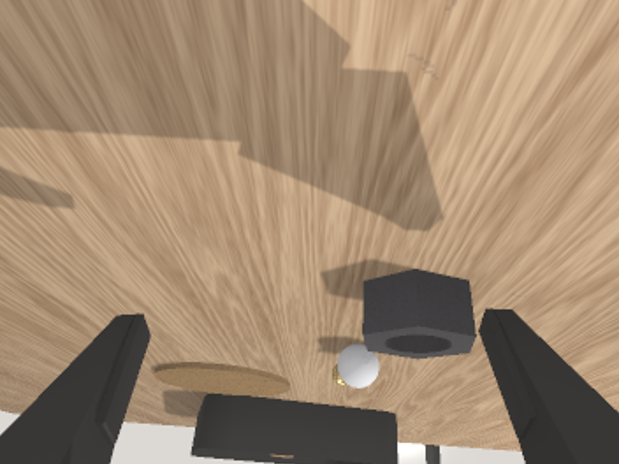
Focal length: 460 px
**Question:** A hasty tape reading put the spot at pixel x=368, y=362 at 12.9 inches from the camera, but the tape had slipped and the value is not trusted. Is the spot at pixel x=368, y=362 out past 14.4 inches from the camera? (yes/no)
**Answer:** no

